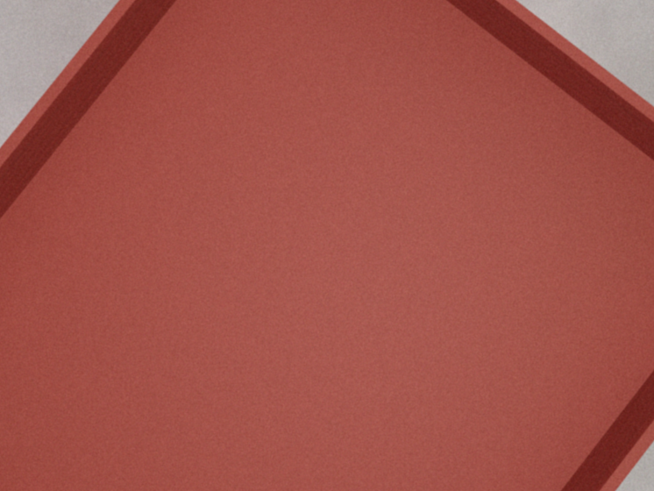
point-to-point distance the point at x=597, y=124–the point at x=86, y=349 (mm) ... 165
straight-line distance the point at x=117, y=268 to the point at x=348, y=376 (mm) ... 75
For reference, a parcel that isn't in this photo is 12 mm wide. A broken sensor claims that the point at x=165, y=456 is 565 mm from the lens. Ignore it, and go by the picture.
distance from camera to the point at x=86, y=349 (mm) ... 281
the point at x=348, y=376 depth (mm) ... 279
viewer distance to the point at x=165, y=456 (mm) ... 279
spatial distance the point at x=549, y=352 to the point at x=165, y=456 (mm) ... 116
